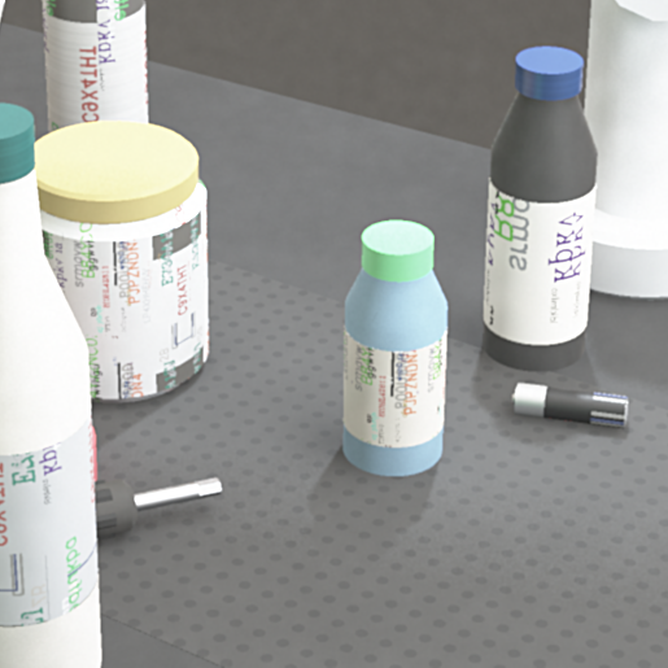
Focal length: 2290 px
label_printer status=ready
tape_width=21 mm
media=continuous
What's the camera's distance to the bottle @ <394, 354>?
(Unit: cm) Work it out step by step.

Physical span ≈ 11.3 cm
Opposite edges: (391, 475), (398, 222)
Span in pixels = √((398 - 391)² + (475 - 222)²) = 253 px
Distance = focal length × physical span / span in pixels = 2290 × 11.3 / 253 = 102.3 cm
